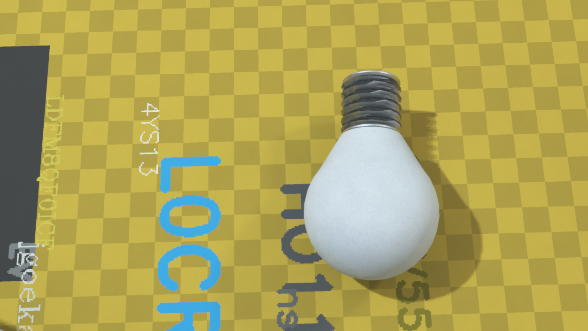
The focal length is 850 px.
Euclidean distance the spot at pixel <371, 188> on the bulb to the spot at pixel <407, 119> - 7.7cm
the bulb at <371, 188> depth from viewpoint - 32.2cm
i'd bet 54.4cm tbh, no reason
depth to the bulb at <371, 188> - 32.2cm
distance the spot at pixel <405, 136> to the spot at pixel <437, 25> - 5.9cm
